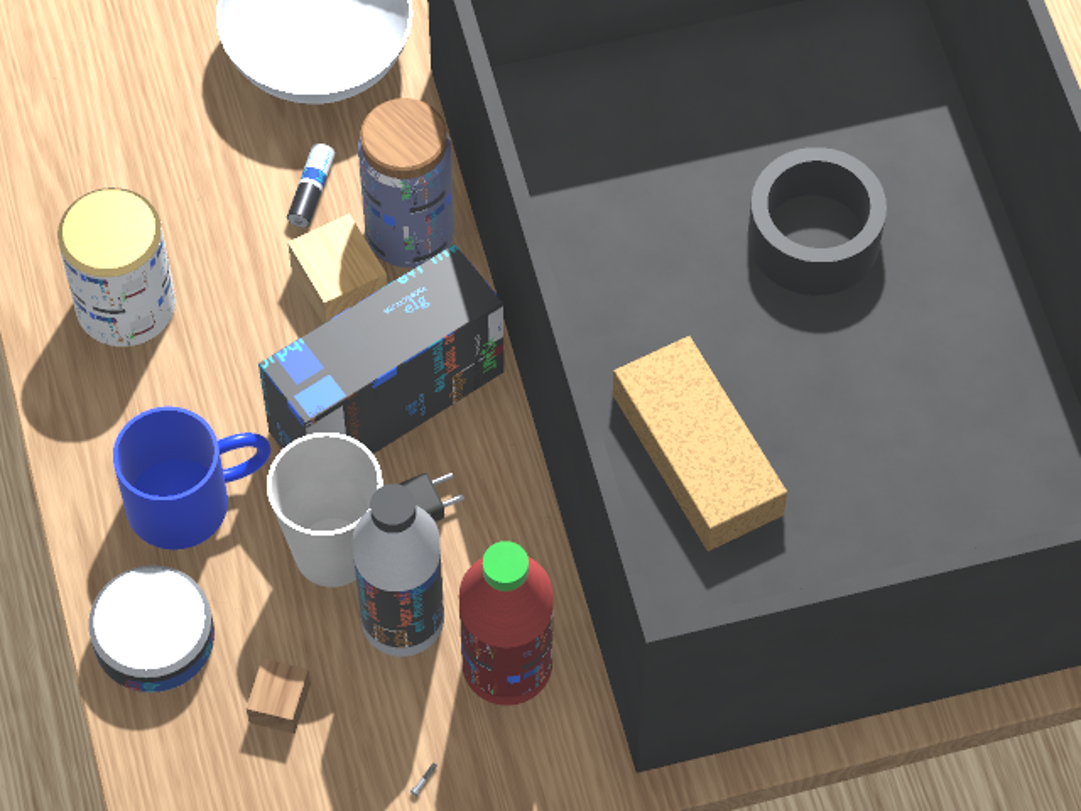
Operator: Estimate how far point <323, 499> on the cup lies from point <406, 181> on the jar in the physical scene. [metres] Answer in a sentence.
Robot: The vector from point <406, 181> on the jar to point <323, 499> on the cup has a length of 0.23 metres.
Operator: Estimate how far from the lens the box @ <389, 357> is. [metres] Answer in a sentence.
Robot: The z-distance from the camera to the box @ <389, 357> is 2.24 metres.
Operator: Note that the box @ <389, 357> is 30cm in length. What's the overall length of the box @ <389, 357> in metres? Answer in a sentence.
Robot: The true length of the box @ <389, 357>, not its pixel size, is 0.3 metres.
